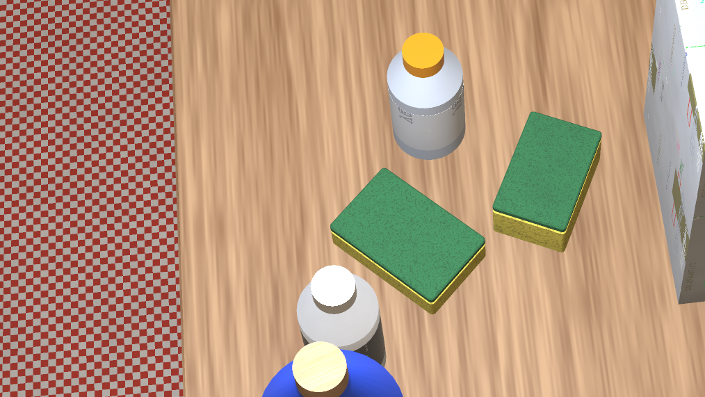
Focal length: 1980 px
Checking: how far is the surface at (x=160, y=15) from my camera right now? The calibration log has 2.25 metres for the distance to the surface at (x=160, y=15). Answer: 2.25 metres
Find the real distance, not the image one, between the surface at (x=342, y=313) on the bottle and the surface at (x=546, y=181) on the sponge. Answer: 0.17 metres
